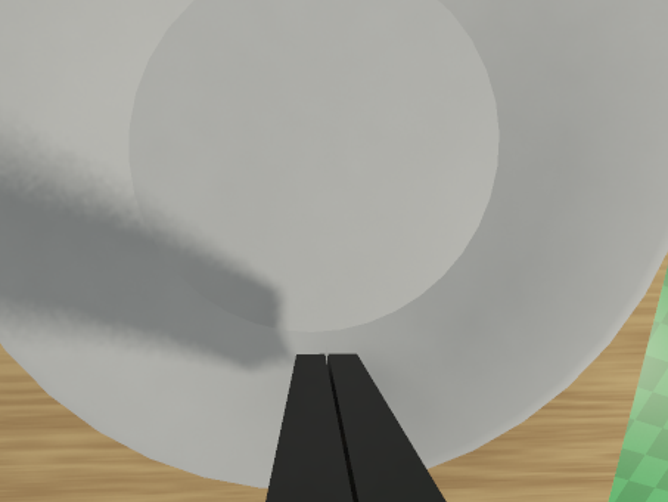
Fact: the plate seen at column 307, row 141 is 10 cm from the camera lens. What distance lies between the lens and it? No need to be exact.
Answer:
10 cm
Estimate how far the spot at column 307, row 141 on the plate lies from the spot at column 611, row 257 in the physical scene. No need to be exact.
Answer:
8 cm
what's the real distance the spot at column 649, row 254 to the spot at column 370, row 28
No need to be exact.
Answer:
8 cm
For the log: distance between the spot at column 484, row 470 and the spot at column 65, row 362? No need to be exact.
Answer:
13 cm
